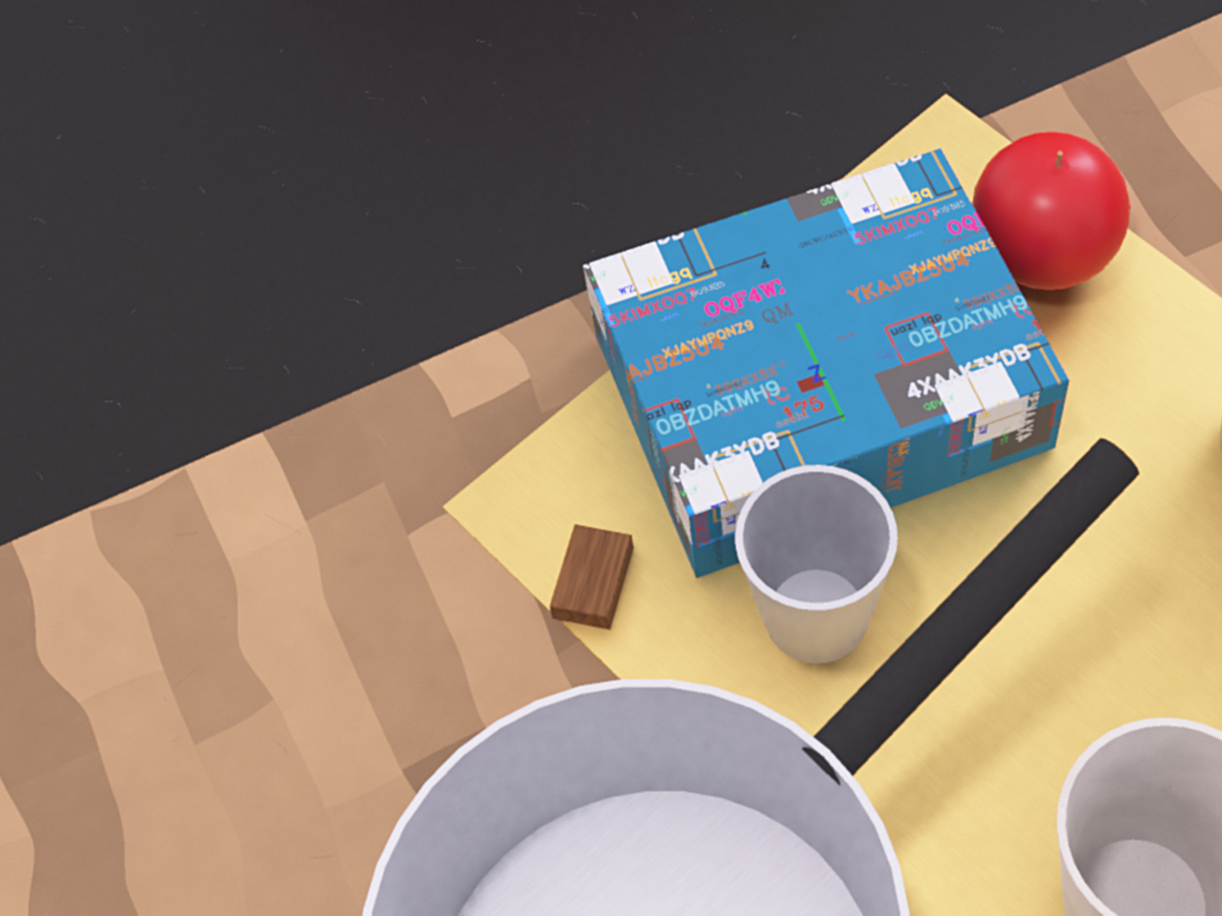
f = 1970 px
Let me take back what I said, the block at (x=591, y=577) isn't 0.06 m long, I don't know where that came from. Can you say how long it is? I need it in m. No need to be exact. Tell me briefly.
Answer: I'd say 0.05 m.
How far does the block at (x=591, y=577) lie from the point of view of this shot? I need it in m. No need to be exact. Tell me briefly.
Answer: About 0.9 m from the camera.
